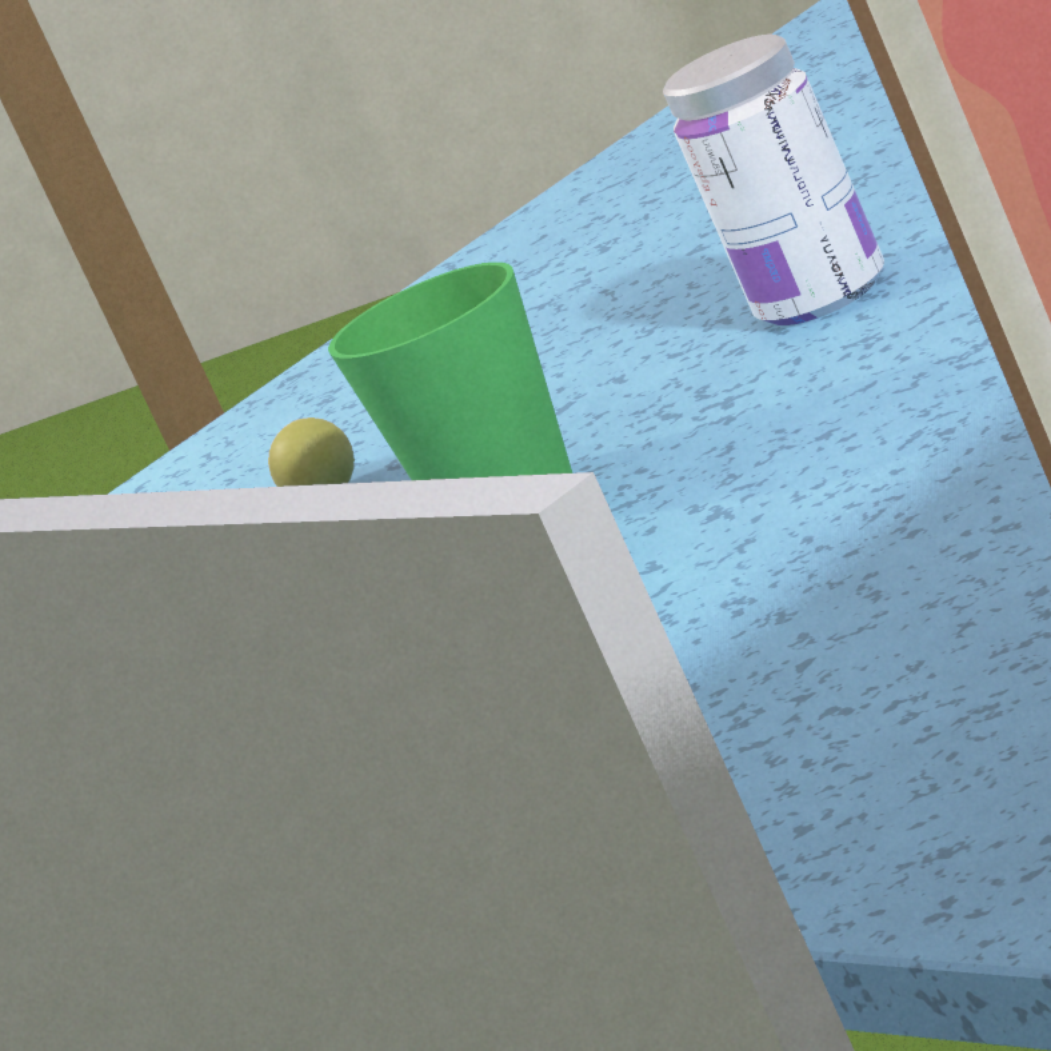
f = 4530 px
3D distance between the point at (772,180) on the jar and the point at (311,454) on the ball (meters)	0.25
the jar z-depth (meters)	2
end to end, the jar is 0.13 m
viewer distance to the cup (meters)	1.95
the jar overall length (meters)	0.13
